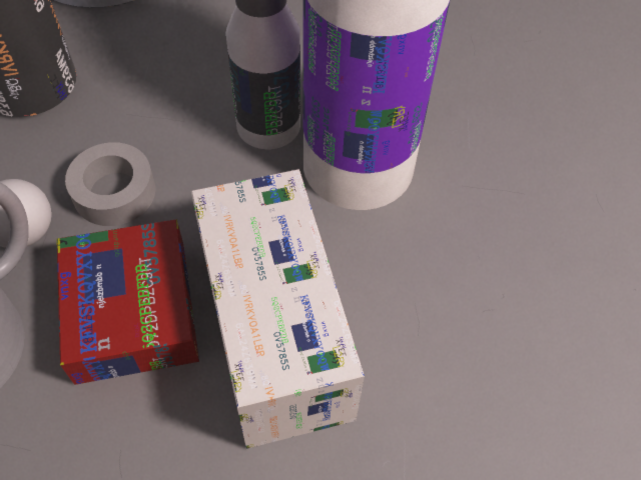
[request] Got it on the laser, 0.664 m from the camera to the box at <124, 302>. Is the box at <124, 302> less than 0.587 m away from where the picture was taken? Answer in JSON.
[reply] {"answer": false}
